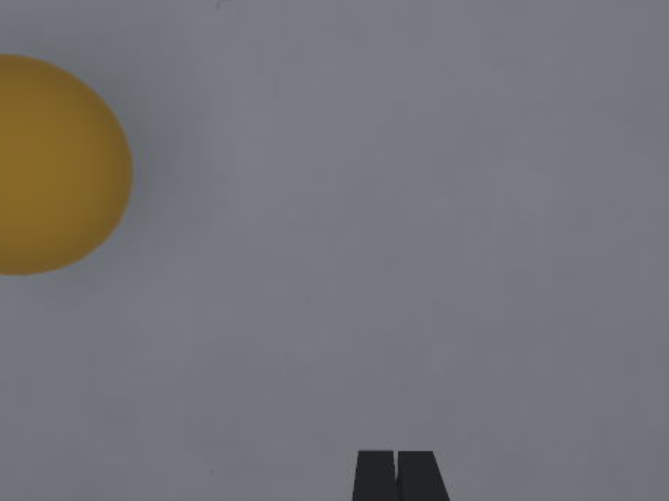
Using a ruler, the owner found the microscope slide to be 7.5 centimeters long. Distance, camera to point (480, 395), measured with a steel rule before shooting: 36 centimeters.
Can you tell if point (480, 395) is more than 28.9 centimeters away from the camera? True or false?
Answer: true
